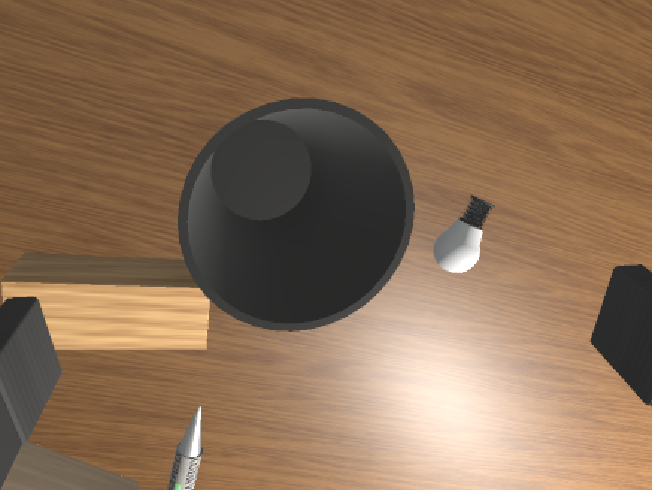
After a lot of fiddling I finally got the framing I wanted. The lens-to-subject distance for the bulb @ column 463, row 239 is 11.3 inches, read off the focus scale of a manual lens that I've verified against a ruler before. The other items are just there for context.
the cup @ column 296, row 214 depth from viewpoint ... 10.5 inches
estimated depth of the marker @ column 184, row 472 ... 11.7 inches
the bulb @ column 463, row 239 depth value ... 11.3 inches
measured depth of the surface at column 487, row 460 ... 15.1 inches
